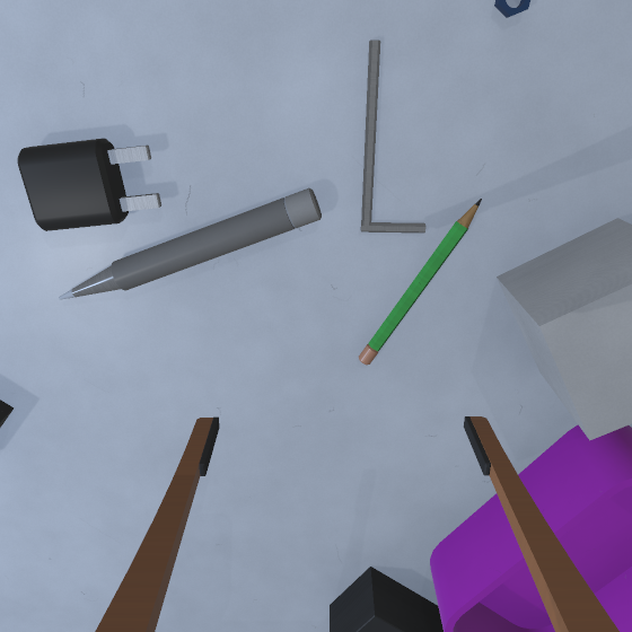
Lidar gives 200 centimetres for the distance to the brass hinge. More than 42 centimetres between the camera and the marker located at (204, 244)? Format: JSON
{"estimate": false}
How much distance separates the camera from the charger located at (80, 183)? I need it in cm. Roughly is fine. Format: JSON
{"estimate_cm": 25}
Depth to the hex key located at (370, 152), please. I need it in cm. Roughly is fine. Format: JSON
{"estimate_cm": 26}
